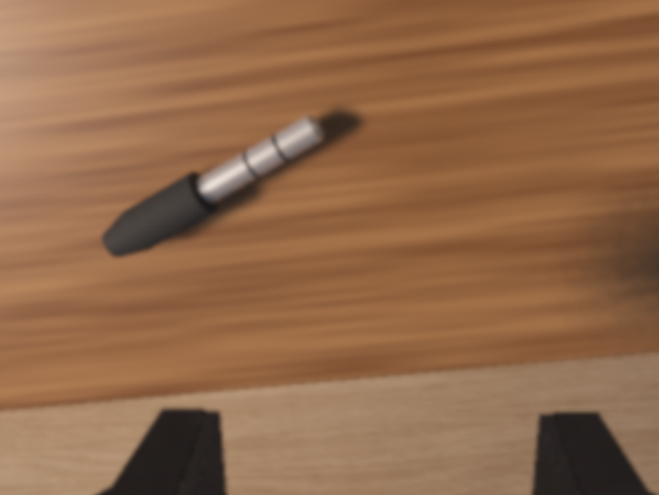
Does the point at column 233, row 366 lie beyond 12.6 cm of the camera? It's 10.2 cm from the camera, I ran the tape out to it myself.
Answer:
No.
